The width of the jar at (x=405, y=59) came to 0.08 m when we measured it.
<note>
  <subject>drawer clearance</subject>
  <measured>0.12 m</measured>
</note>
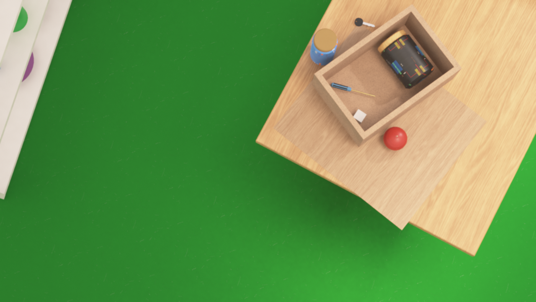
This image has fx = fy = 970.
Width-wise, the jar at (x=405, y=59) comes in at 0.08 m.
